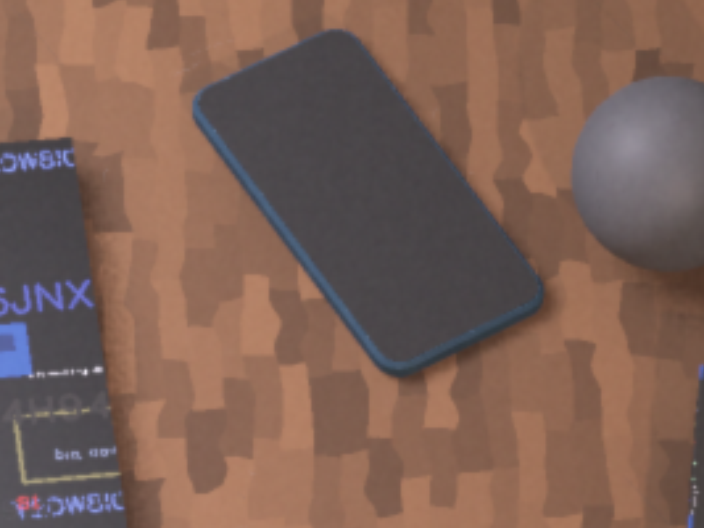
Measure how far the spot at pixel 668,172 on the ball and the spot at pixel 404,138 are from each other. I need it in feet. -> 0.4 ft
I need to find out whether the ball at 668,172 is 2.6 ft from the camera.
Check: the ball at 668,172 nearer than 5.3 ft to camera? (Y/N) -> N
